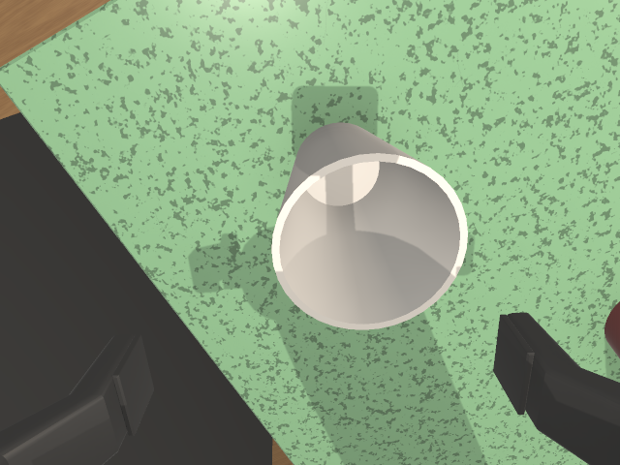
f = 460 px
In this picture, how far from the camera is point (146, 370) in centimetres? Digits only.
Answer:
13.6
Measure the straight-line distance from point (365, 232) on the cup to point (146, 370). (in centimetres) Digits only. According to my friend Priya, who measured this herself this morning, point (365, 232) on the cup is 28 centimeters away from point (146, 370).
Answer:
28
